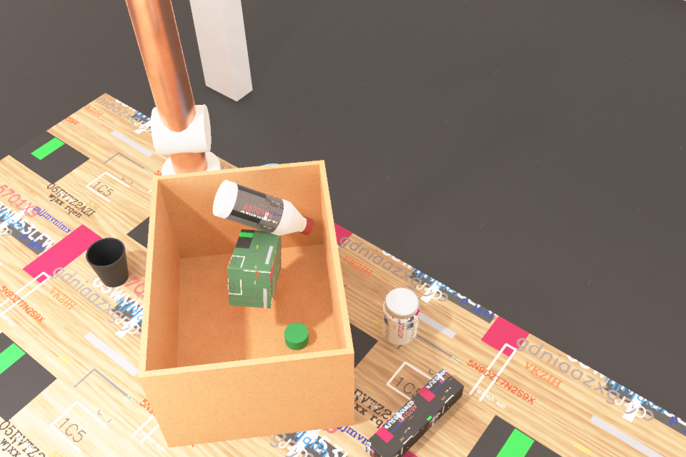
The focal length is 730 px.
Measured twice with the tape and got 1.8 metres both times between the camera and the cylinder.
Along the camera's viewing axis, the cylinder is 1.8 metres out.
